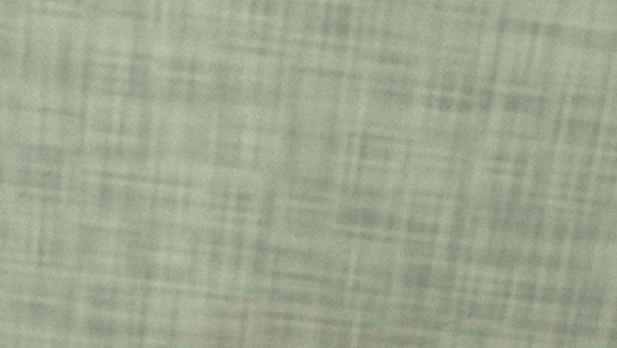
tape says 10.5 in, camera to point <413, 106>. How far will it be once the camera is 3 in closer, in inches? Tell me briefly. It works out to 7.5 in.
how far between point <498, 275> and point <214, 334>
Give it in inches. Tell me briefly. It comes to 3.3 in.
